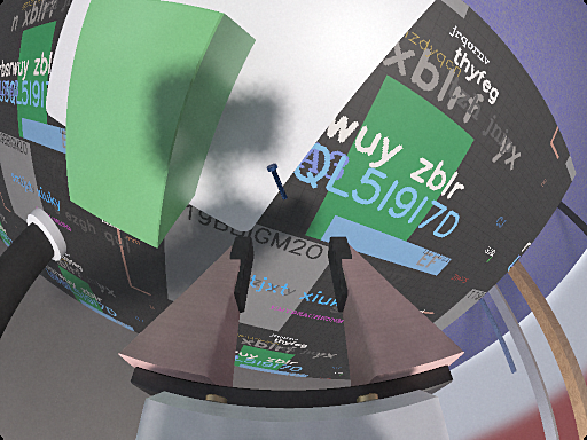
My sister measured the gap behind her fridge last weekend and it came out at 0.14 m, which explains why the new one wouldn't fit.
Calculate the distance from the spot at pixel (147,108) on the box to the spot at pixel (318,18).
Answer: 0.108 m
